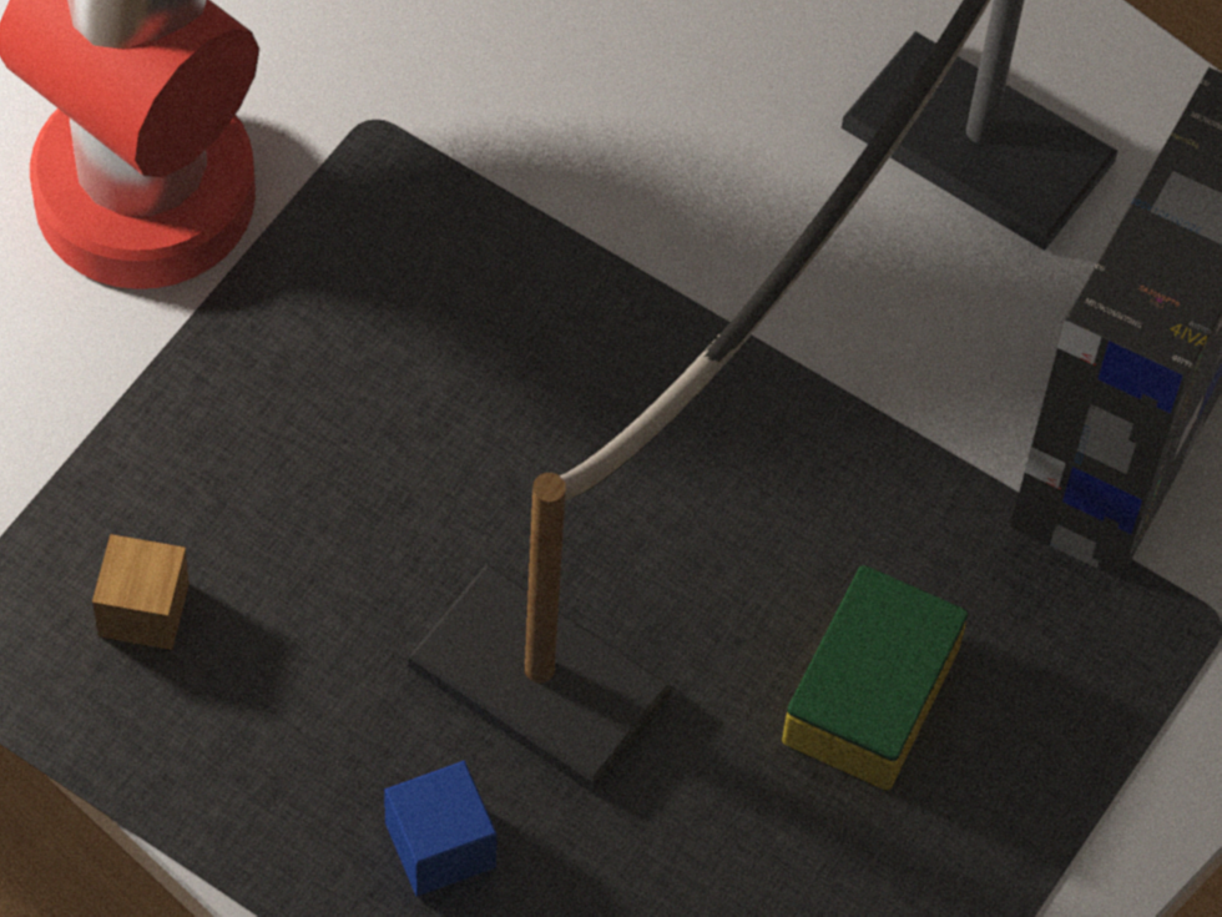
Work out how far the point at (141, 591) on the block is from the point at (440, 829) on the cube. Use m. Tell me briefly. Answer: About 0.19m apart.
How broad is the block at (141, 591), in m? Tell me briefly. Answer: 0.04m wide.
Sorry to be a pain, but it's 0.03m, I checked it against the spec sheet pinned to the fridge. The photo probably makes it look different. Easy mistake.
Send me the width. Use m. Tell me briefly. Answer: 0.03m wide.
